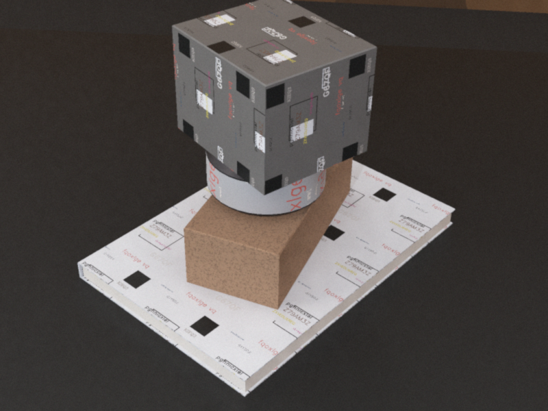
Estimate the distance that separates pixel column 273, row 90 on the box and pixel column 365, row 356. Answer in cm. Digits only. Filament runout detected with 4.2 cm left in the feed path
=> 19.2
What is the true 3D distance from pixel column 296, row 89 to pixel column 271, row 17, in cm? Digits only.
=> 8.3
